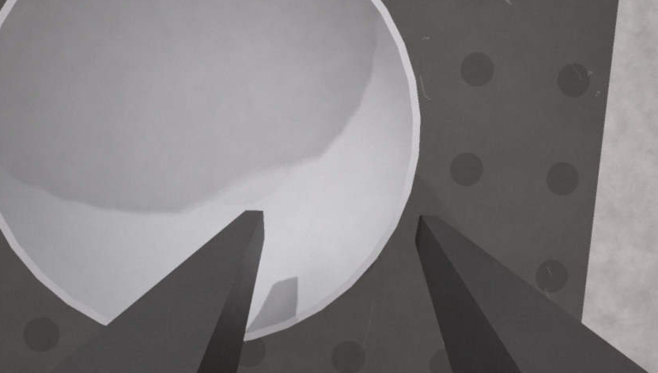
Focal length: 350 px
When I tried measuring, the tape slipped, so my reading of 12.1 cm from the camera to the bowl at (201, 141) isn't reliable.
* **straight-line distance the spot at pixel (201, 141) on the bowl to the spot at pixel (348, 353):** 14.2 cm.
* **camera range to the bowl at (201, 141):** 18.5 cm.
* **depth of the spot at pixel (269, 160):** 18.7 cm.
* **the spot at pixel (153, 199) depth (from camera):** 18.1 cm.
